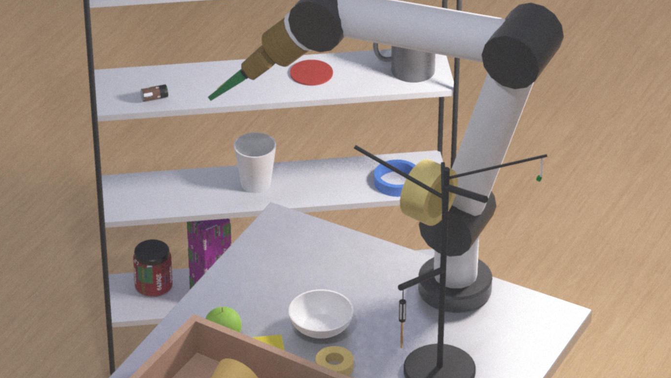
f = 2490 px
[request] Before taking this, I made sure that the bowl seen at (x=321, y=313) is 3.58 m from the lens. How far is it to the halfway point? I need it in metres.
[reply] 1.79 m
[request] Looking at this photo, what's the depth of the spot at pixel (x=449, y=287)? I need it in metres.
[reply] approx. 3.59 m
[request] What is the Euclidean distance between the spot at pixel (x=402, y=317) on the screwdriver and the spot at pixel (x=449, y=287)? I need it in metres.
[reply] approx. 0.28 m
